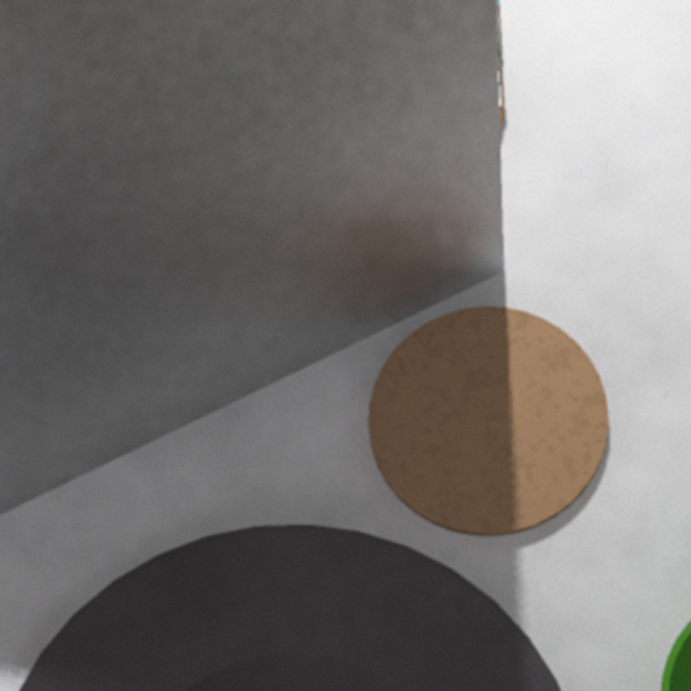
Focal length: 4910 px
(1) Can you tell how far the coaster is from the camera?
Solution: Close to 6.2 feet.
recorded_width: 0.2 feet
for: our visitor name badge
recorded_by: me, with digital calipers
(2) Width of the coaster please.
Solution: Looks like 0.3 feet.
